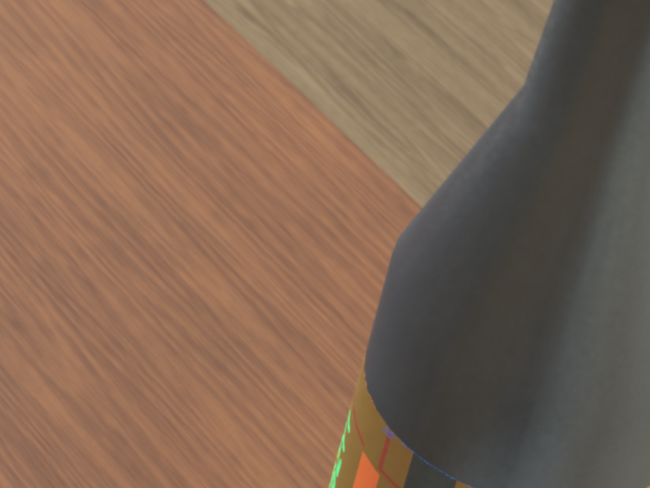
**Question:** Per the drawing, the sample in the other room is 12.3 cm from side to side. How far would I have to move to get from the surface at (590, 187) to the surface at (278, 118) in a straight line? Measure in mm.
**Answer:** 318 mm

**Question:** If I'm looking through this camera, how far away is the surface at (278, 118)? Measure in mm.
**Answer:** 700 mm

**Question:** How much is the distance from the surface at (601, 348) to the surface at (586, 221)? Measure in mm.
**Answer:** 23 mm

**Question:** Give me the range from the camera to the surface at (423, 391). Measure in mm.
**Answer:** 411 mm

